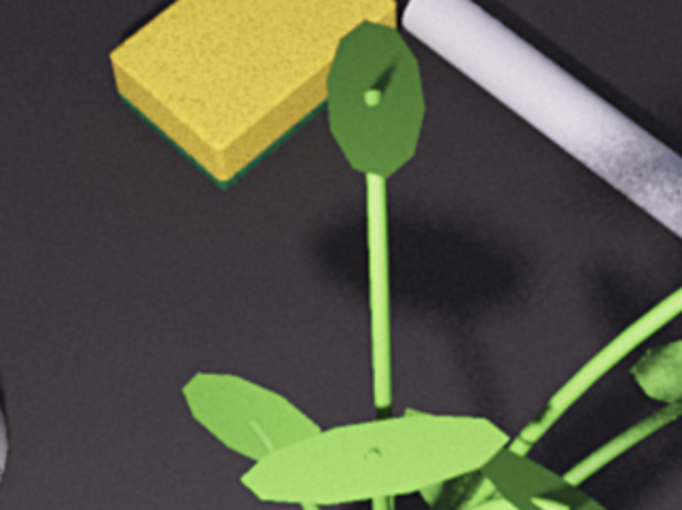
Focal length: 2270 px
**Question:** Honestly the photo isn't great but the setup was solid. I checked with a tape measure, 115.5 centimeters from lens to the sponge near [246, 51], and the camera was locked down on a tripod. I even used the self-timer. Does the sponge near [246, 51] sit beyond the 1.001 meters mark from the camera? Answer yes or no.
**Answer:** Yes.

